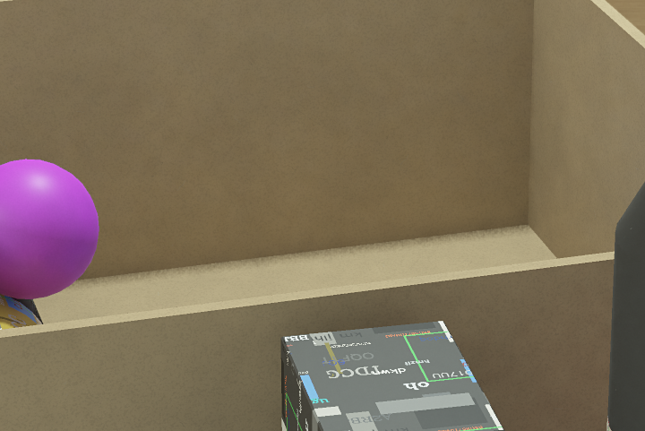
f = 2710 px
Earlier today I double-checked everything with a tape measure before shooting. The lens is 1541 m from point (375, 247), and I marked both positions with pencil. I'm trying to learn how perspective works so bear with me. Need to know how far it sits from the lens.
1541 m can't be right. It looks like about 1541 millimeters.
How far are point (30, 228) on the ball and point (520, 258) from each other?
It comes to 364 millimeters.
